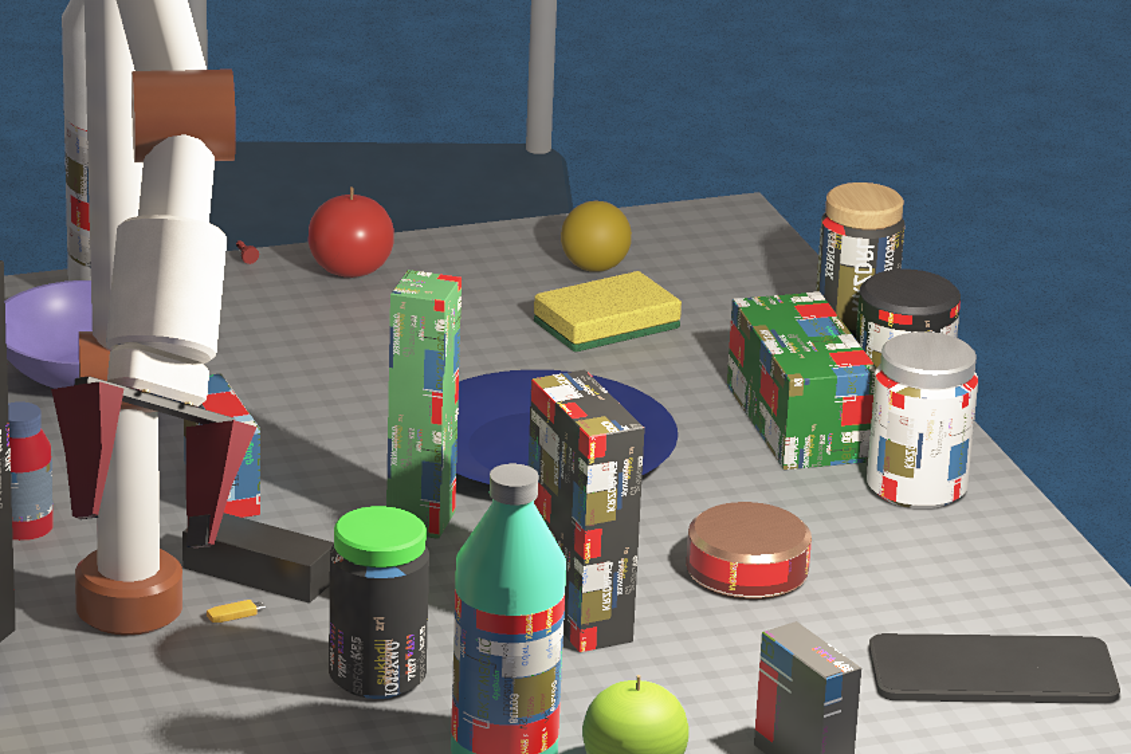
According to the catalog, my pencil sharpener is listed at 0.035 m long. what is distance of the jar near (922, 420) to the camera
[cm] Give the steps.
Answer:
True size ≈ 12.5 cm
Endpoints: (915, 508), (930, 333)
Size in the image = sqrt((930 - 915)^2 + (508 - 333)^2) = 176 px
Focal length ≈ 3990 px
Distance from the camera = focal length * true size / size in the image = 3990 * 12.5 / 176 = 283.4 cm
